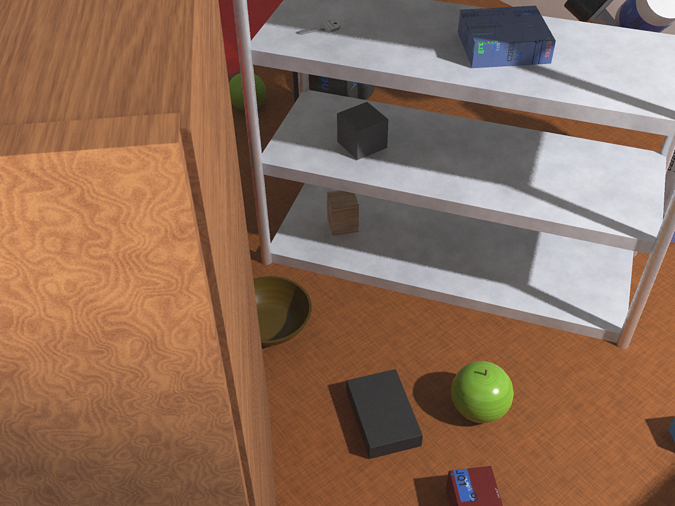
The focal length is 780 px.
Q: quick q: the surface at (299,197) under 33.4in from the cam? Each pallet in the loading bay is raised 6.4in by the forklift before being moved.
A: nope
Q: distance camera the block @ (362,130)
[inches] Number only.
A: 35.8
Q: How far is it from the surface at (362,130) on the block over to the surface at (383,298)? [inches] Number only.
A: 8.8
